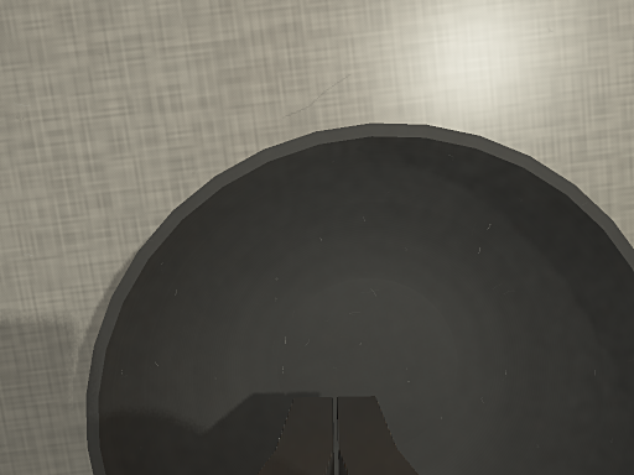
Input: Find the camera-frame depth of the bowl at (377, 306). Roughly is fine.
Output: Close to 17 cm.
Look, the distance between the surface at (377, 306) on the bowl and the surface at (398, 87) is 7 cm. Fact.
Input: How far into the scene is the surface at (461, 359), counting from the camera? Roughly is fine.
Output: It's 18 cm away.
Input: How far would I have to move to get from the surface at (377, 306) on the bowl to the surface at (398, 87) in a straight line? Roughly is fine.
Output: I get 7 cm.
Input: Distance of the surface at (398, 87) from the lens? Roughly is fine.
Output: The camera is 17 cm from the surface at (398, 87).
